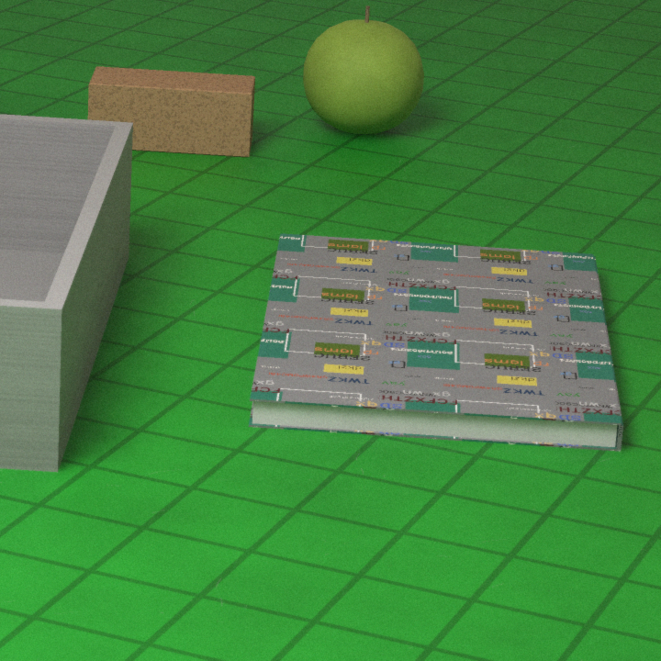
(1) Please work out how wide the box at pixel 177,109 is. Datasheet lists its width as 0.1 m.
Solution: 0.1 m
